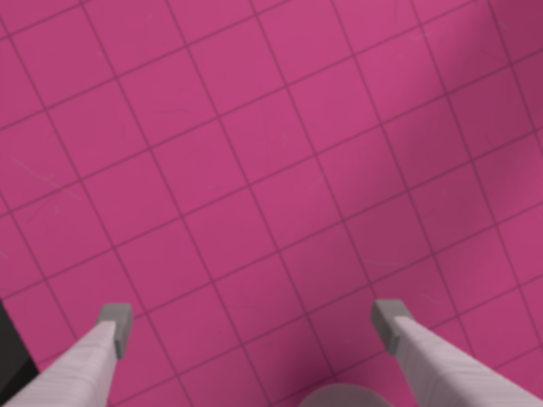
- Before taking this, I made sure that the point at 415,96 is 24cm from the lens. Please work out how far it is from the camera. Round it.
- 24cm
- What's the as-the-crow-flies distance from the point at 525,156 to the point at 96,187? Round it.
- 26cm
